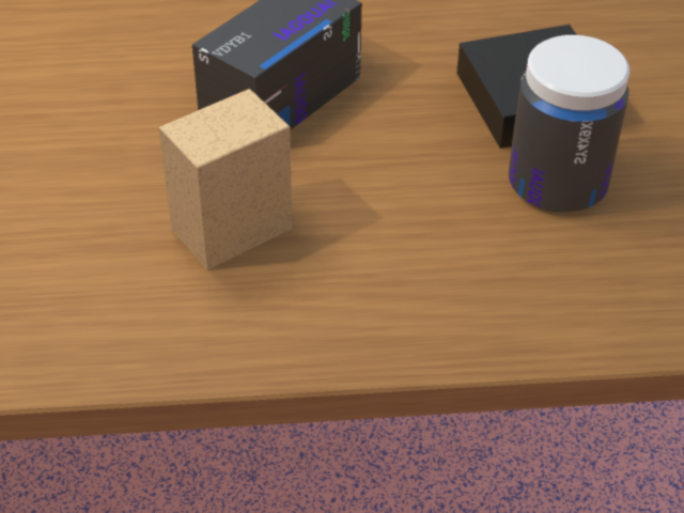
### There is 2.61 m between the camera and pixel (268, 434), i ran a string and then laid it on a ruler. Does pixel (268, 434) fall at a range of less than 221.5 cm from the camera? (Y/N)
N.

